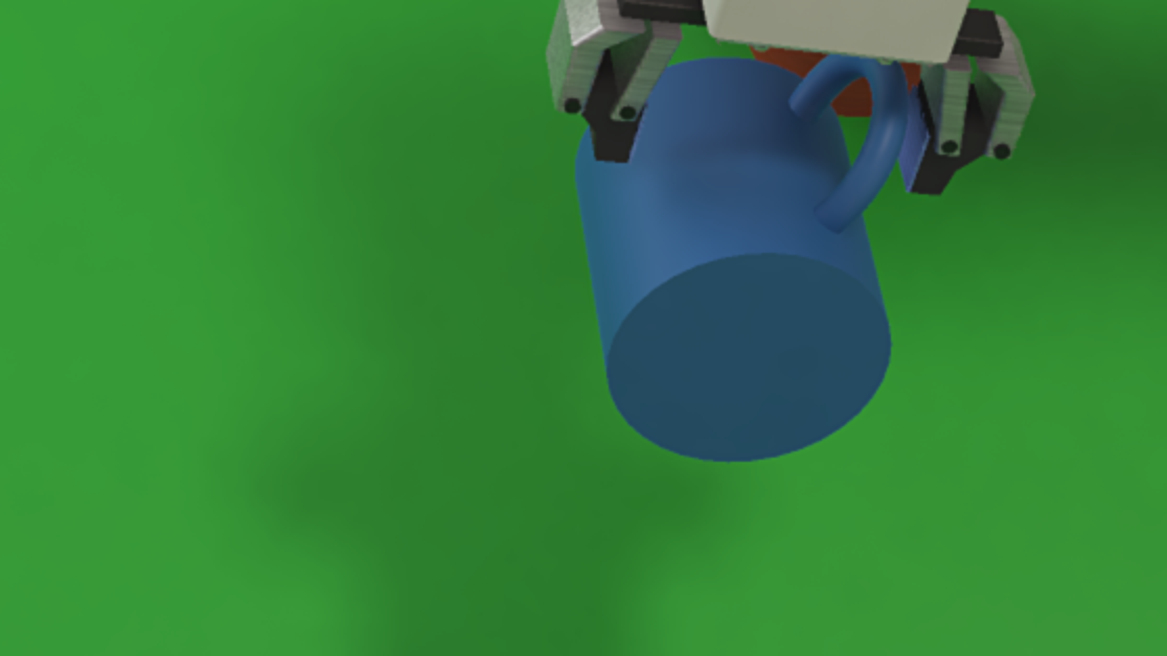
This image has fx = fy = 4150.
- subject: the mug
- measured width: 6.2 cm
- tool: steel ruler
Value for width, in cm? 6.2 cm
